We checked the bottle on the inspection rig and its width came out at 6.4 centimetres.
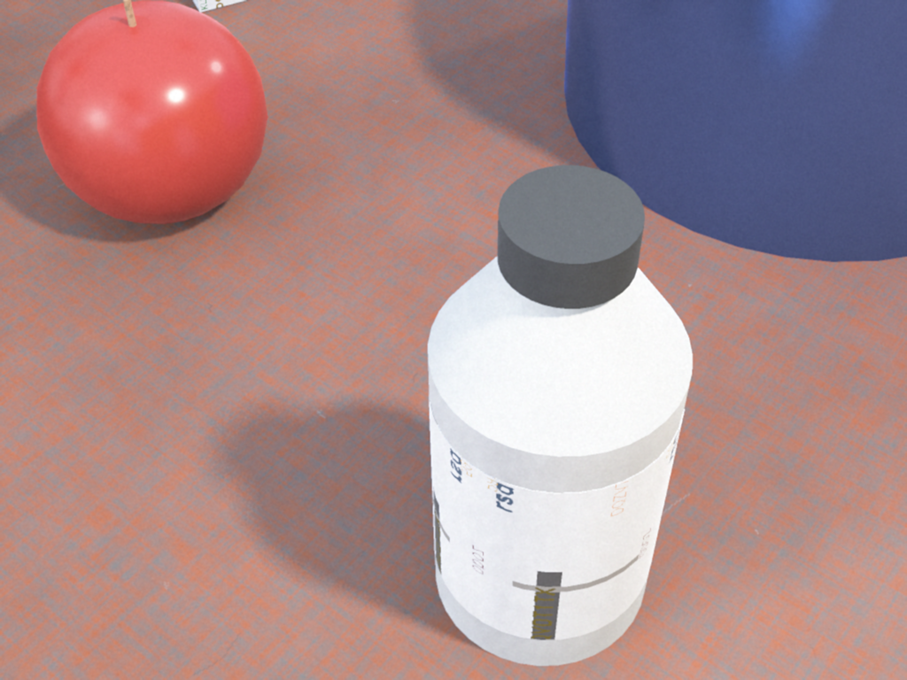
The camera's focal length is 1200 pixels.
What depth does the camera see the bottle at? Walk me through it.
True size ≈ 6.4 cm (as stated)
Opposite edges: (429, 389), (676, 440)
Size in pixels = sqrt((676 - 429)^2 + (440 - 389)^2) = 252 px
Depth = focal length * true size / size in pixels = 1200 * 6.4 / 252 = 30.5 cm
